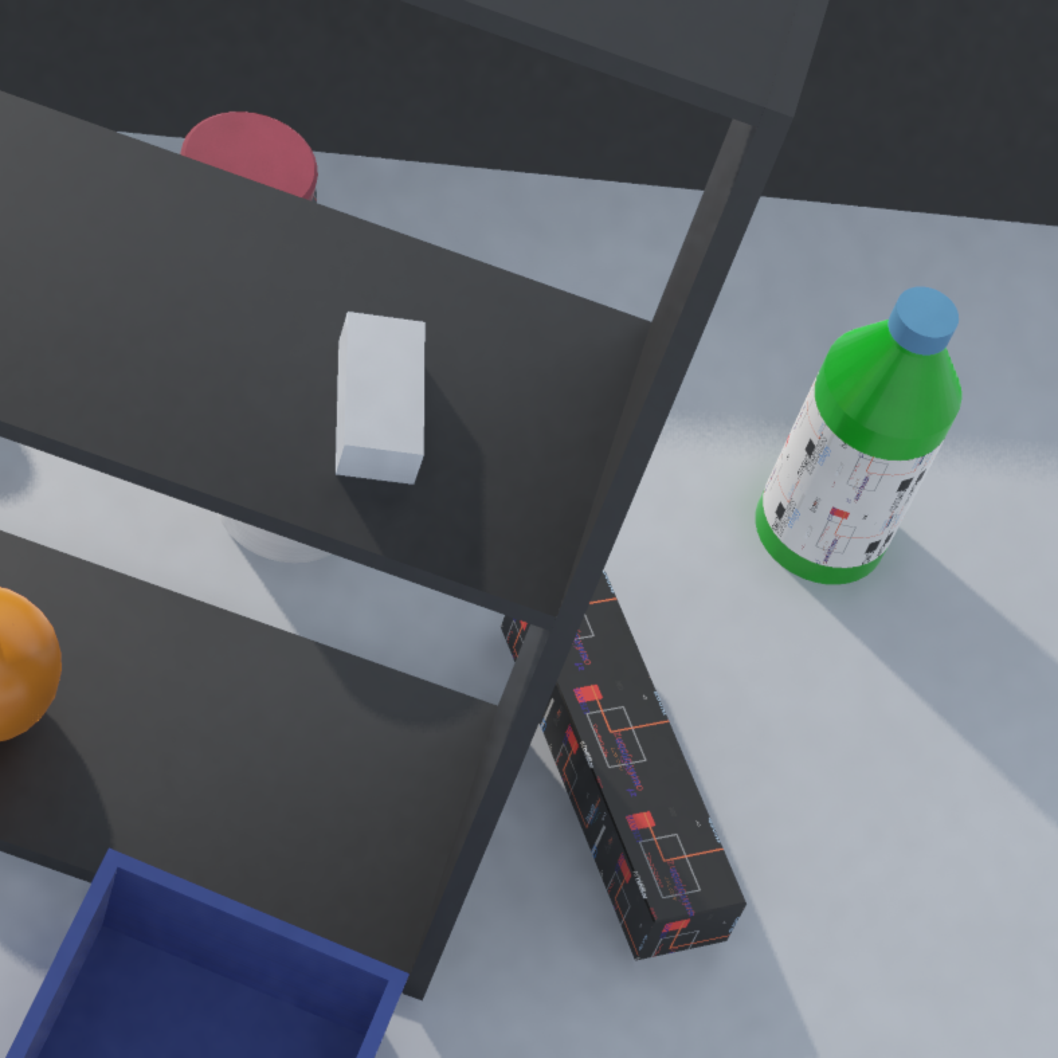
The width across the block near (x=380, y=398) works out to 0.03 m.
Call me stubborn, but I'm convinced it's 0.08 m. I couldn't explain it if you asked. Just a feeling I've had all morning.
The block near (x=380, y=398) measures 0.03 m across.
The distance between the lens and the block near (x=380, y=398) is 1.39 m.
